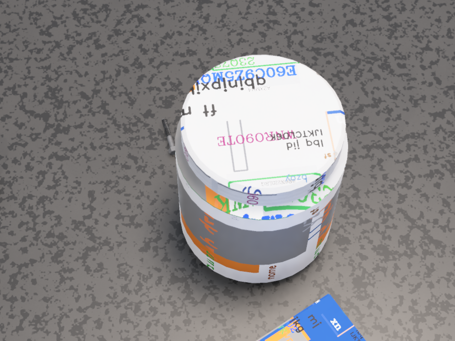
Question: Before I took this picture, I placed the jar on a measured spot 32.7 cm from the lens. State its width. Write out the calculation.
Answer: Depth ≈ 32.7 cm (from the question)
Edge pixels: (177, 168), (344, 168)
Size in the image = 344 - 177 = 167 px
Focal length ≈ 930 px
Actual size = depth × size in the image / focal length = 32.7 × 167 / 930 = 5.9 cm
